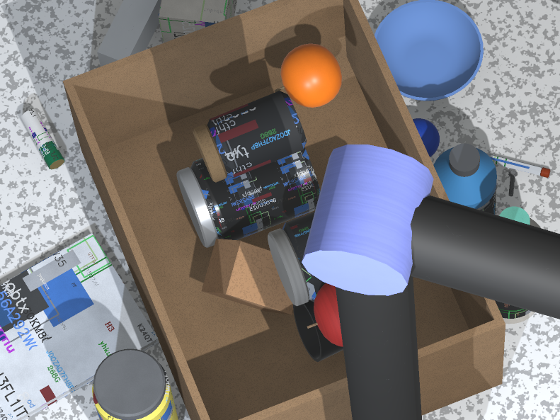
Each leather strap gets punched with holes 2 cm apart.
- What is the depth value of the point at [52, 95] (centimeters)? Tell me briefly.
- It's roughly 319 cm from the lens.
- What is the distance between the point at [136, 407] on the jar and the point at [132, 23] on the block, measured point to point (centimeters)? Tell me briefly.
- About 47 cm, straight-line.
